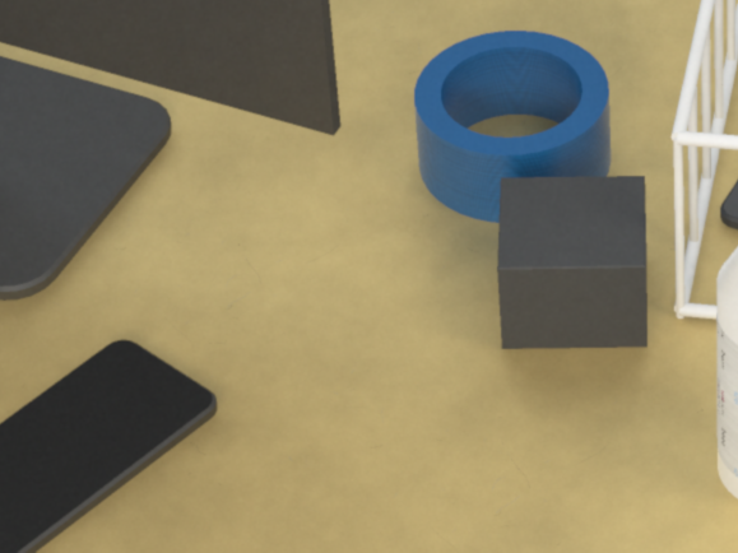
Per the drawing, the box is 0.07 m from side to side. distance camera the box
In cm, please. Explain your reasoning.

Actual size = 7.0 cm, as given
Edge pixels: (497, 263), (646, 261)
Size in the image = √((646 - 497)² + (263 - 261)²) = 149 px
Focal length ≈ 3630 px
Distance = focal length · actual size / size in the image = 3630 · 7.0 / 149 = 170.5 cm
